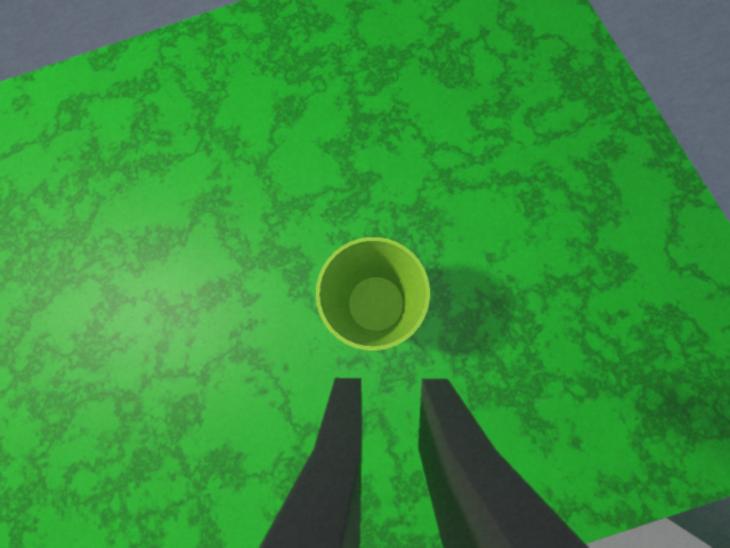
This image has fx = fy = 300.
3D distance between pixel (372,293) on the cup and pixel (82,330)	32.9 centimeters
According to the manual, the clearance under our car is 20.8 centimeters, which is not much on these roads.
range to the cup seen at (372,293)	32.4 centimeters
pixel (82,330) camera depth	34.3 centimeters
